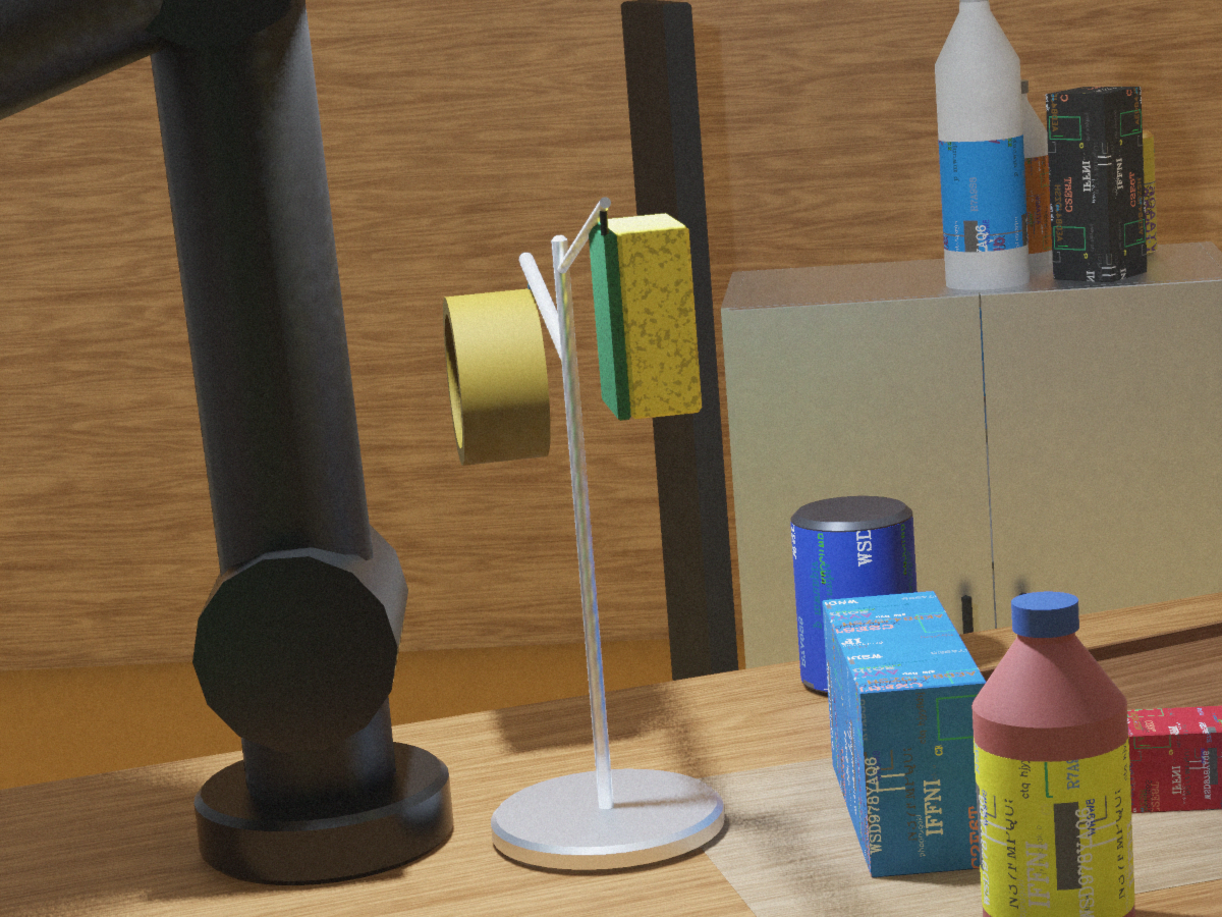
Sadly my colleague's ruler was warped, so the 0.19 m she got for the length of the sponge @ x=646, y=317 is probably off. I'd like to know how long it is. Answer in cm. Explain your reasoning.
Distance ≈ 118.8 cm
Opposite edges: (637, 216), (653, 416)
Apparent size = sqrt((653 - 637)^2 + (416 - 216)^2) = 201 px
Focal length ≈ 2620 px
True size = distance * apparent size / focal length = 118.8 * 201 / 2620 = 9.1 cm
